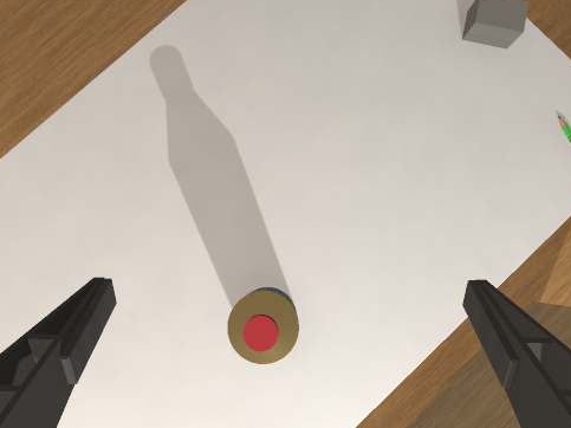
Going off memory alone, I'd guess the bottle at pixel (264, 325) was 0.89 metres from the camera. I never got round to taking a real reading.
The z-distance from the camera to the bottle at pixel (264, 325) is 0.411 metres.
